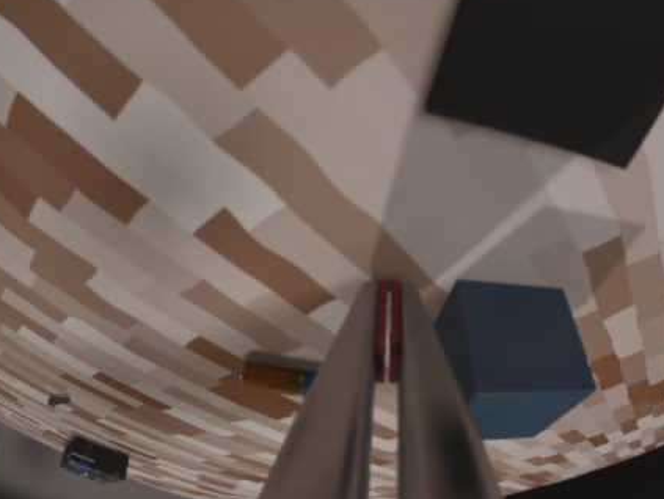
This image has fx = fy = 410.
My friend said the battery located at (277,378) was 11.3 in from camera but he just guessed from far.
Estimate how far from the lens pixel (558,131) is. Around 3 in.
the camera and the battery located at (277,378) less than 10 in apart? Yes.
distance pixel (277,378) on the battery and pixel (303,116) Around 4.1 in.
